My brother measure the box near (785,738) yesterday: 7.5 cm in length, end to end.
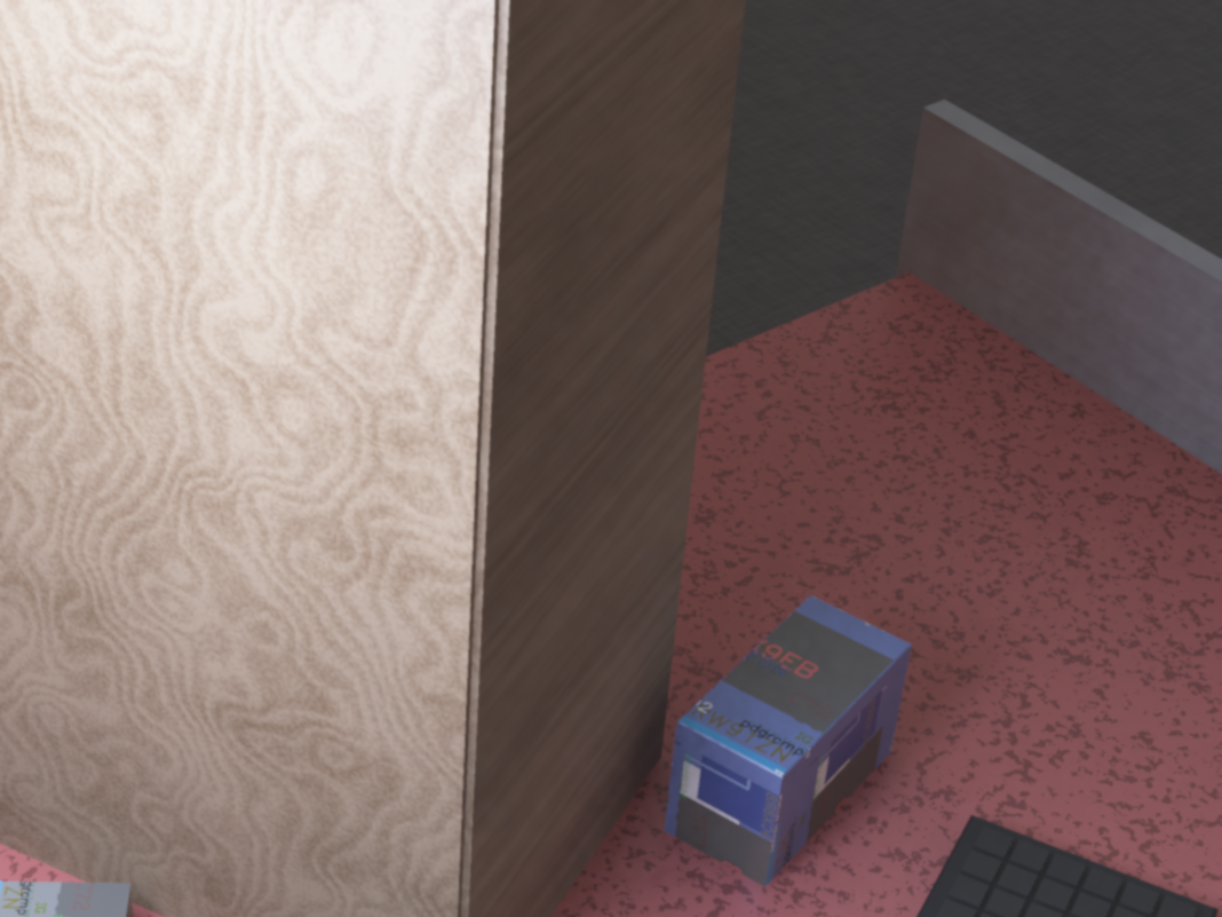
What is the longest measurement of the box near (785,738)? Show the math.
Physical size = 7.5 cm (given)
There's nothing to calculate: the length is 7.5 cm.
